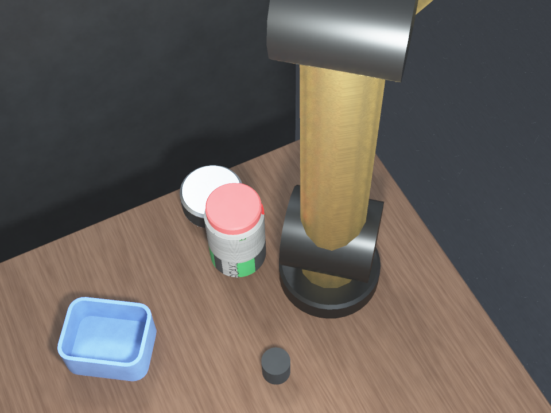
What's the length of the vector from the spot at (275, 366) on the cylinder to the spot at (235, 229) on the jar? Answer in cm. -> about 16.7 cm
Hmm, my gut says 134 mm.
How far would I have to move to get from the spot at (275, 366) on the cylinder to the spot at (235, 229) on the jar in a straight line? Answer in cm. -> about 16.7 cm
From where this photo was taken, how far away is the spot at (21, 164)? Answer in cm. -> about 128.6 cm
